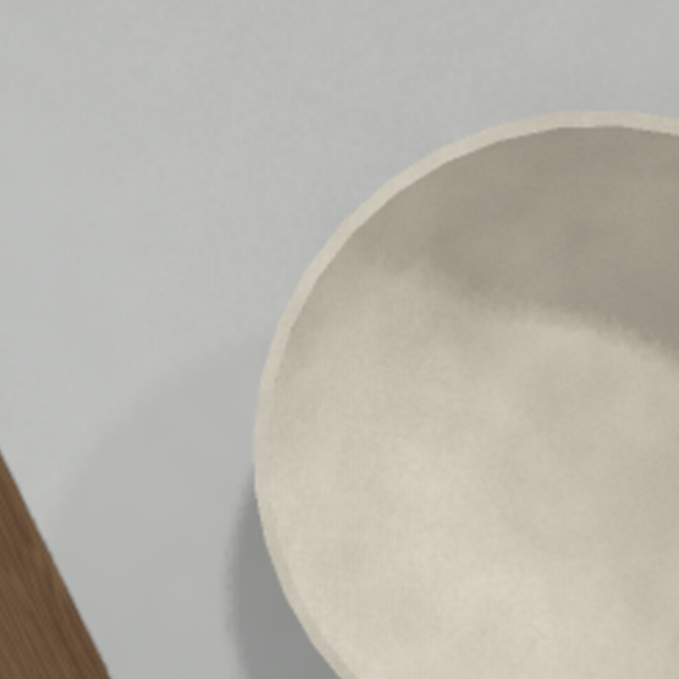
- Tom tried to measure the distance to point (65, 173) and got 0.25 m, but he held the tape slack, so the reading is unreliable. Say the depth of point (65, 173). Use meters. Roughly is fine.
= 0.29
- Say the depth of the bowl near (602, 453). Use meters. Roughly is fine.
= 0.25
